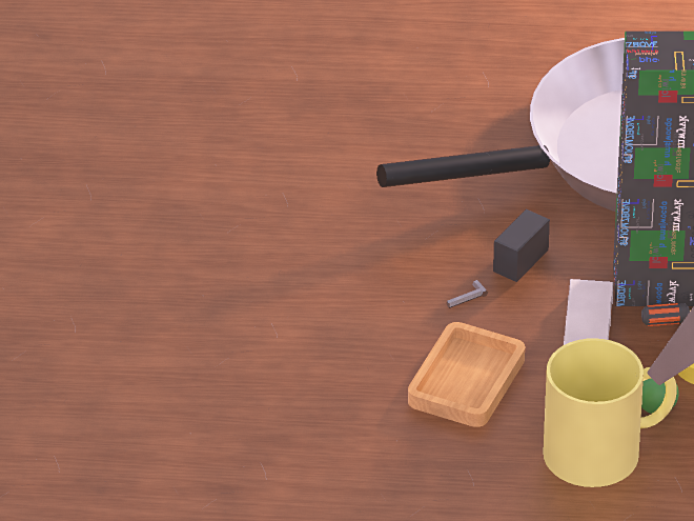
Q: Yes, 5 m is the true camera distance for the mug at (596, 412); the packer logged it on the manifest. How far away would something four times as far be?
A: 20 m.
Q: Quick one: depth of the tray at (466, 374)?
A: ~5.17 m.
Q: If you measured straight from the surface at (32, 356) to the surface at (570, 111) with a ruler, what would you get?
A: ~0.62 m.
